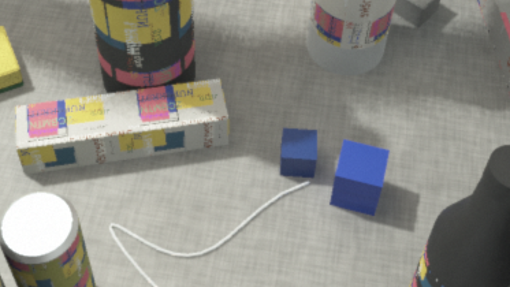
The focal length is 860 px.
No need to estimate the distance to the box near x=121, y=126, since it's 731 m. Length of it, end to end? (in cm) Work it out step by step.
731 m can't be right, so I'll go by the picture.
Depth ~ 73.1 cm
Opposite edges: (17, 140), (225, 112)
Span in pixels = sqrt((225 - 17)**2 + (140 - 112)**2) = 210 px
Physical span = depth * span in pixels / focal length = 73.1 * 210 / 860 = 17.8 cm
